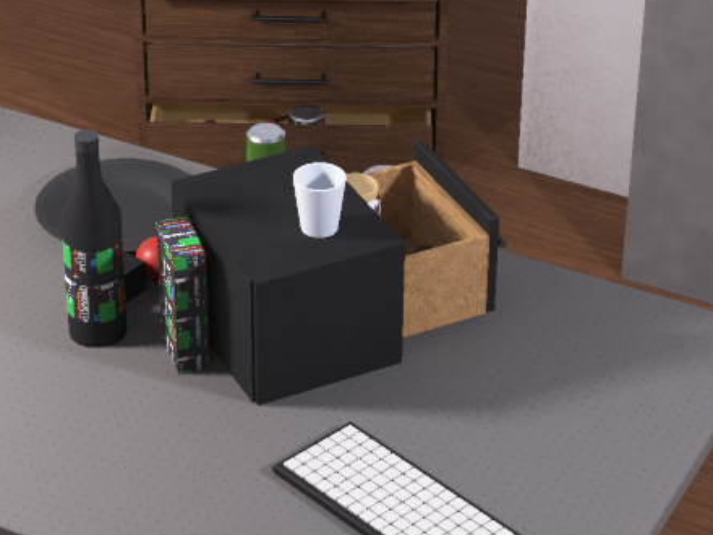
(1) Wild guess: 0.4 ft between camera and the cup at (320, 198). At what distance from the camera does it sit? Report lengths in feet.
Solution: 10.1 ft
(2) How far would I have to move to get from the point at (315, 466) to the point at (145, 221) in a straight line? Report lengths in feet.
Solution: 2 ft
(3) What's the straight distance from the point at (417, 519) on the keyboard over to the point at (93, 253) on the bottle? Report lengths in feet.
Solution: 1.8 ft
